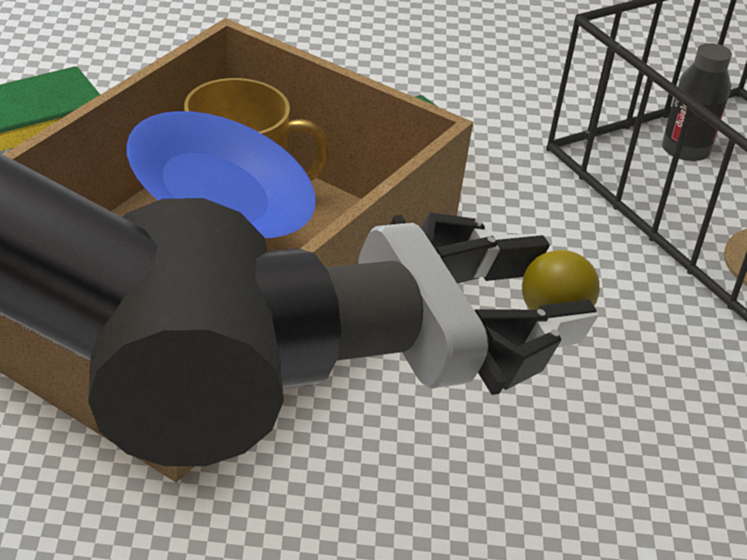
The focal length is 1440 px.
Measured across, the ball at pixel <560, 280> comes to 4.1 cm.
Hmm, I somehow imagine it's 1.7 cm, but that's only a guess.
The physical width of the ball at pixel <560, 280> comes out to 4.1 cm.
